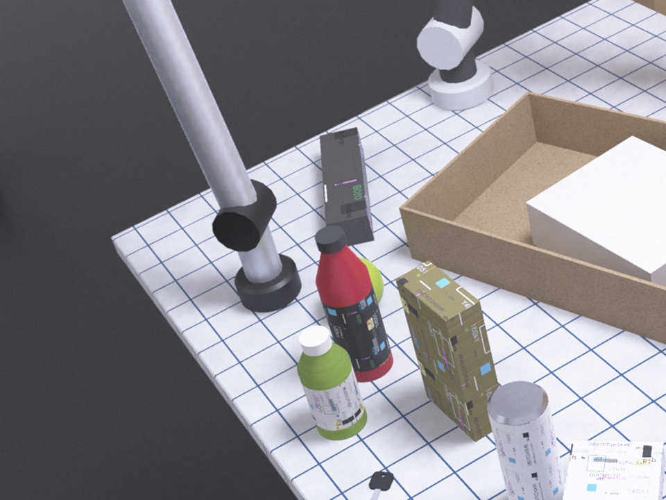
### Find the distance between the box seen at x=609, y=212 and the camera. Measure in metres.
1.4m.

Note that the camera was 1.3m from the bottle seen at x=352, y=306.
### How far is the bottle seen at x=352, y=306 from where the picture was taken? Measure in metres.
1.3m.

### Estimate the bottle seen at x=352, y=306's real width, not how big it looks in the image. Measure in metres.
0.05m.

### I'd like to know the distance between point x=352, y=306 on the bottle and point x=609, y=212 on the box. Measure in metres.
0.31m.

